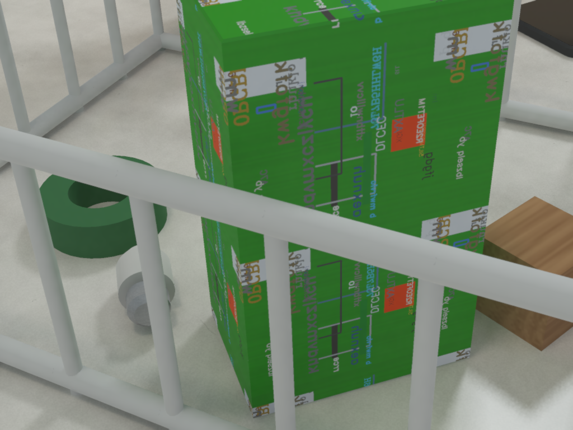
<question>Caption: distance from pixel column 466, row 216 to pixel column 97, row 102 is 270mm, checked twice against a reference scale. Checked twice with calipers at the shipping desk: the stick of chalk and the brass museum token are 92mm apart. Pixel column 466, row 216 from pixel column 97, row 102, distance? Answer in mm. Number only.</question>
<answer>270</answer>
